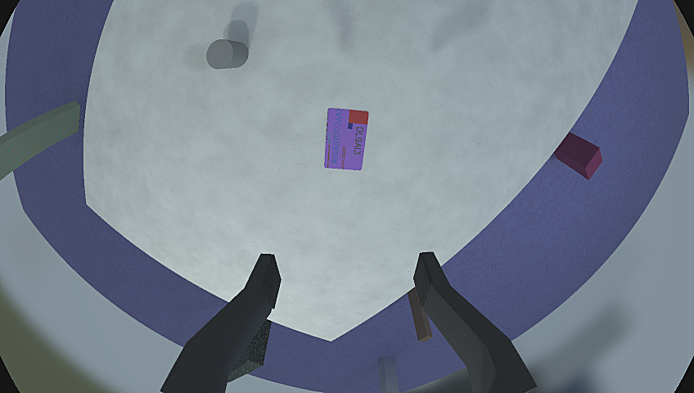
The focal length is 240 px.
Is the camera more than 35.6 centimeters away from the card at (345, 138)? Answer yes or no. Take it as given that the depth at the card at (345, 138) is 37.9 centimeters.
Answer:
yes
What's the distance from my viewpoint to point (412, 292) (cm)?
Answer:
208.2
